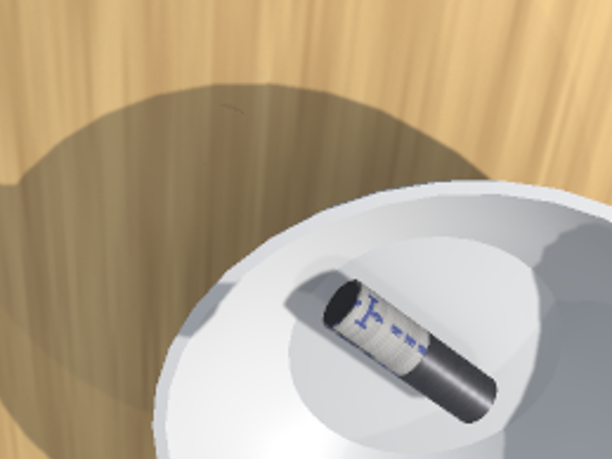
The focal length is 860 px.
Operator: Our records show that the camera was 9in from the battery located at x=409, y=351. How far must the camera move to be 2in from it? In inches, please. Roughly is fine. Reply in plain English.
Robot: That would be 7in.
